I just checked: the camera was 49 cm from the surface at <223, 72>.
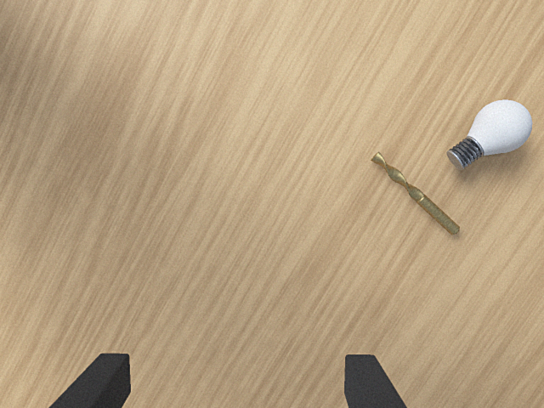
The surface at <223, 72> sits 49 cm from the camera.
